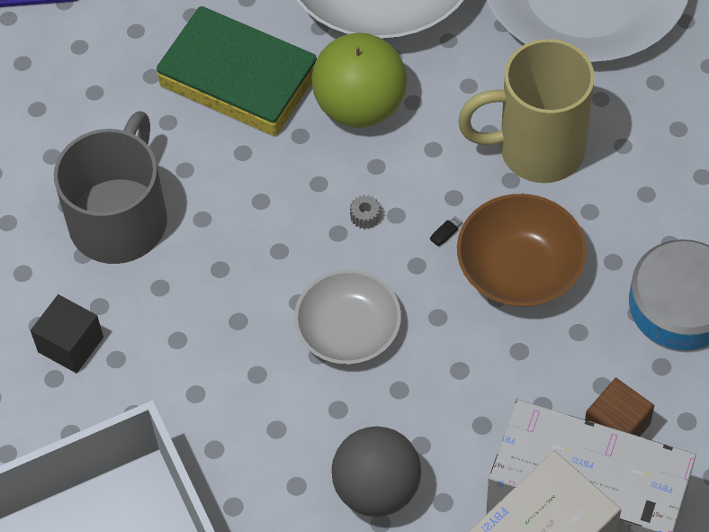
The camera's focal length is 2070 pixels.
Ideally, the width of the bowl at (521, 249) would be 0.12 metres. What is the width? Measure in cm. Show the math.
Depth ≈ 163.9 cm
Edge pixels: (457, 250), (586, 250)
Size in pixels = 586 − 457 = 129 px
Actual size = depth × size in pixels / focal length = 163.9 × 129 / 2070 = 10.2 cm
